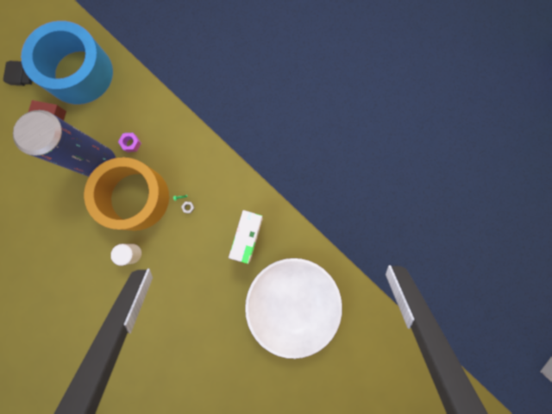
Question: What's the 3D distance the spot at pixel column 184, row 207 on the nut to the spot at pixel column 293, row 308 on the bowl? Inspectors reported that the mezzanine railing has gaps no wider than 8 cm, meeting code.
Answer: 22.7 cm.

